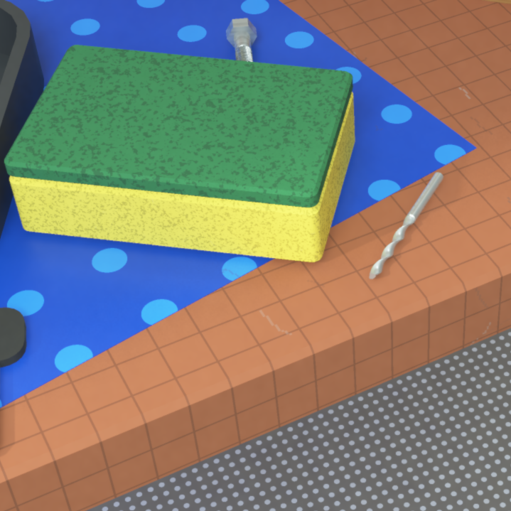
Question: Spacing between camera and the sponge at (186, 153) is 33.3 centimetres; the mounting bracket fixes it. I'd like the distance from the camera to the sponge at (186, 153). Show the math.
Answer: Distance from the camera ≈ 33.3 cm (given)
No estimate is needed, so the answer is 33.3 cm.
